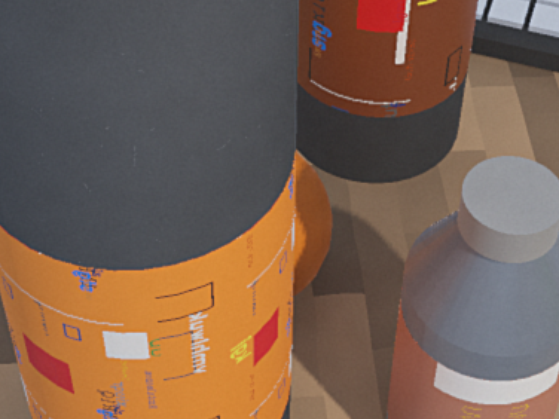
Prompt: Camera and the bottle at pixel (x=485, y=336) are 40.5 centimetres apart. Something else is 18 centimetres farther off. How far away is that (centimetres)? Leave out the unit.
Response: 58.5

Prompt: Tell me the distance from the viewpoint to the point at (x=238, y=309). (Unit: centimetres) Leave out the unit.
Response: 37.8

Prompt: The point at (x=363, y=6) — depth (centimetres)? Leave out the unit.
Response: 49.9

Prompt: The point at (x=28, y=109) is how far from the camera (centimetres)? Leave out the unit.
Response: 30.8

